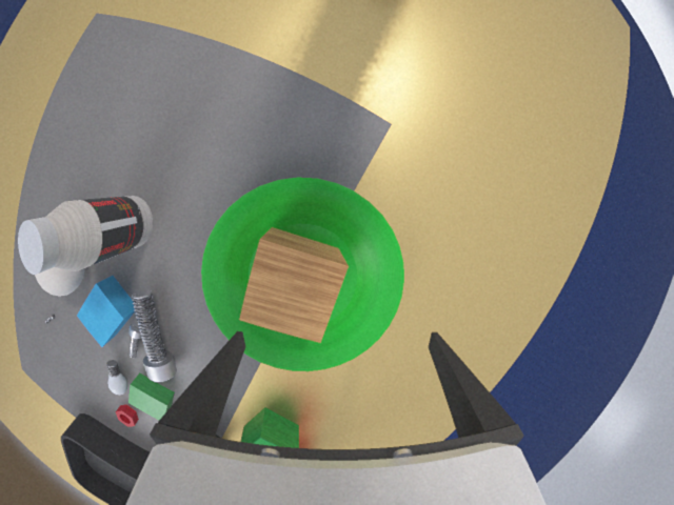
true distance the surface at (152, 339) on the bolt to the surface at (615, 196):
2579 millimetres.
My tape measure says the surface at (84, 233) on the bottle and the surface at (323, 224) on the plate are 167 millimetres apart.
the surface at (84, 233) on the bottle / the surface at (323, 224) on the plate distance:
167 millimetres.
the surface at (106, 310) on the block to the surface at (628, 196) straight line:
2887 millimetres.
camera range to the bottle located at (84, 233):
114 millimetres.
